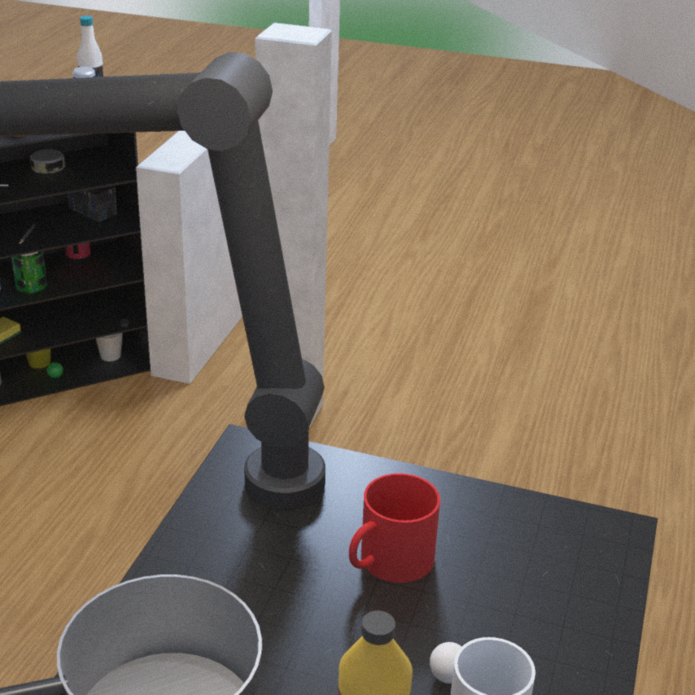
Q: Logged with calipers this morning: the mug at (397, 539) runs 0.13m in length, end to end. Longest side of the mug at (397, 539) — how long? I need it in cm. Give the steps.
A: Real size ≈ 13.0 cm, as given
So the length is 13.0 cm.
